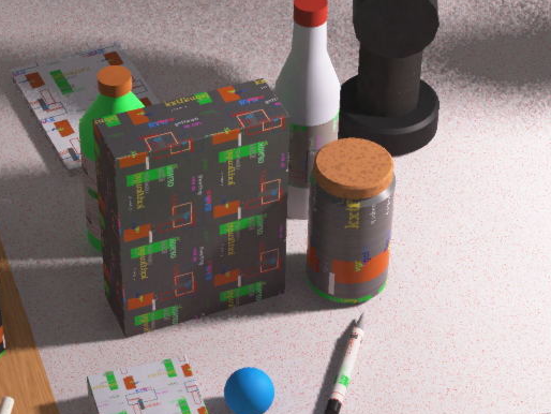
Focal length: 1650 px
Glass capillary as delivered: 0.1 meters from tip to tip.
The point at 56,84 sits 1.73 meters from the camera.
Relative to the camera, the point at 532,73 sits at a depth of 1.78 meters.
